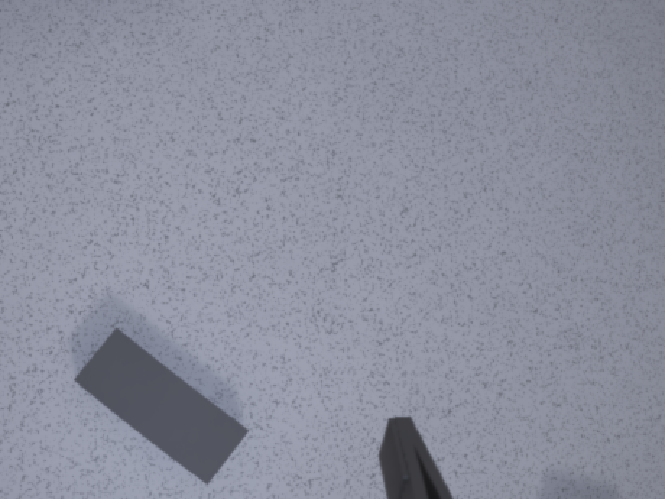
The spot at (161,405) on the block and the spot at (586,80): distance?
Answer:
13.6 inches
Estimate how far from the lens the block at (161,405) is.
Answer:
10.6 inches
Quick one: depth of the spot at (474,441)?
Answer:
12.7 inches
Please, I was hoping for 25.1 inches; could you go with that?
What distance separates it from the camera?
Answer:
12.7 inches
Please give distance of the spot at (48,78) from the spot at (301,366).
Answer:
8 inches
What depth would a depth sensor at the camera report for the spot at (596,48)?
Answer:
16.6 inches
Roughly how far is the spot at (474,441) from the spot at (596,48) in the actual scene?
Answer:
11.4 inches
